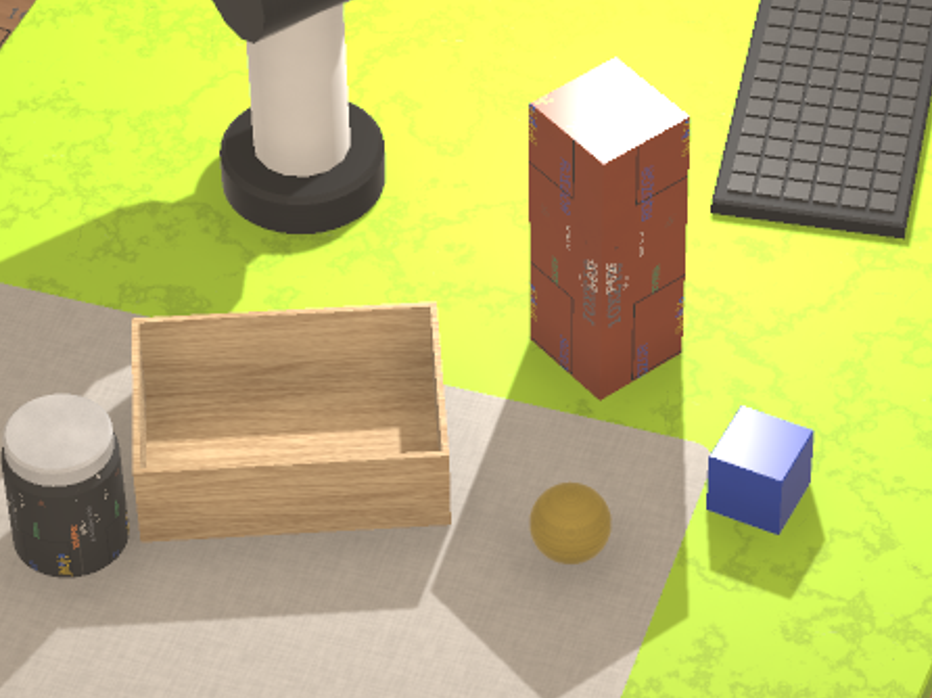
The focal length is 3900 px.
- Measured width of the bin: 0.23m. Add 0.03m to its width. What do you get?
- 0.26m
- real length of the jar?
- approximately 0.13m
